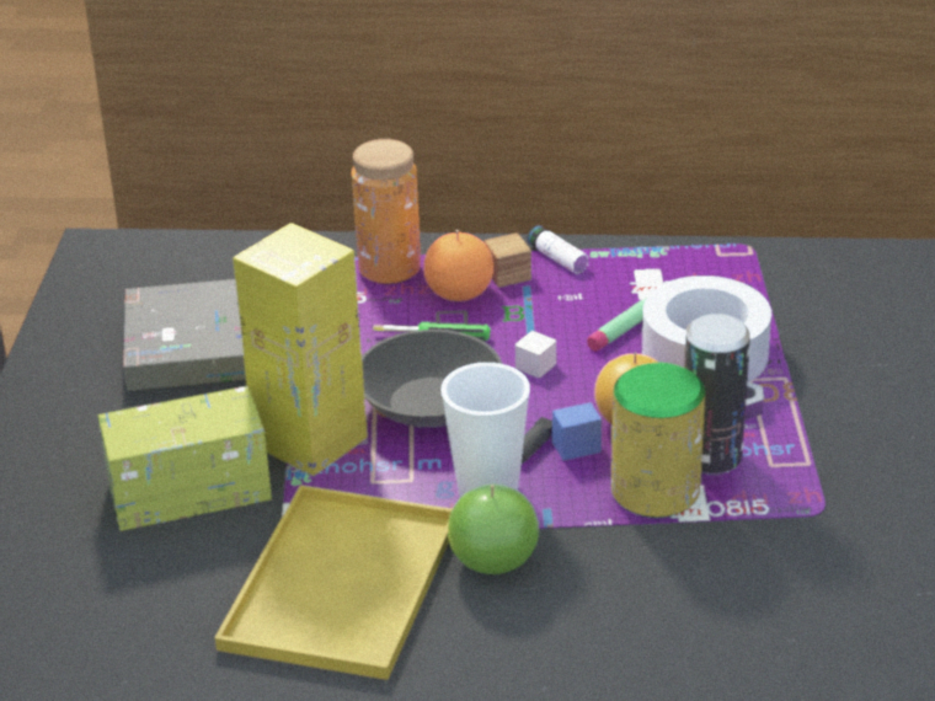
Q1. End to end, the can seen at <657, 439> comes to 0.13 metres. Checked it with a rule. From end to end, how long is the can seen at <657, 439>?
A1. 0.13 metres

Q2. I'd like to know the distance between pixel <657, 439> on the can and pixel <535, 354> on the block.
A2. 0.24 metres

